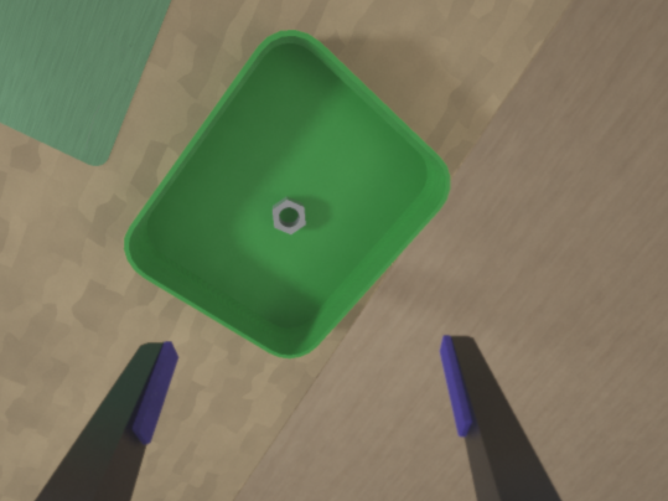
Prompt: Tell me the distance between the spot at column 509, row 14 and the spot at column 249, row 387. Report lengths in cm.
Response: 30.1

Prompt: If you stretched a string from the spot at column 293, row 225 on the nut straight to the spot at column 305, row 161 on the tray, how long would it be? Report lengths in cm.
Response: 4

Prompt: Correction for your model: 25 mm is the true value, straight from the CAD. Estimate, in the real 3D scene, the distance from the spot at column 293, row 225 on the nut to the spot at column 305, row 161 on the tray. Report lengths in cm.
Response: 2.5

